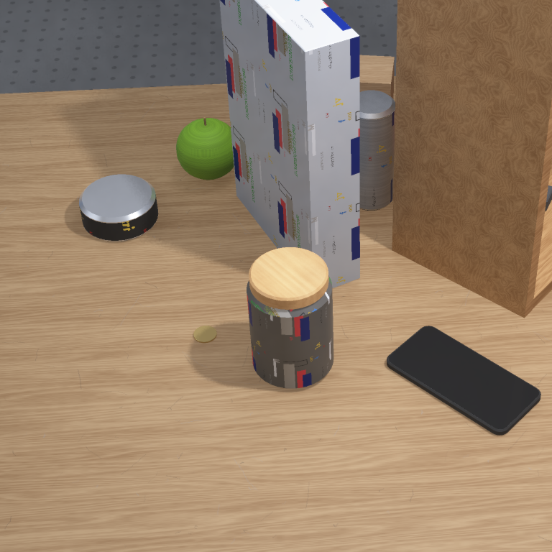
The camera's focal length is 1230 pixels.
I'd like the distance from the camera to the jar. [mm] 1136
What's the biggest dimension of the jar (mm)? 138
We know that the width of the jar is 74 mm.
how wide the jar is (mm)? 74
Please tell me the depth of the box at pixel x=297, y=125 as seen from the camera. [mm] 1114
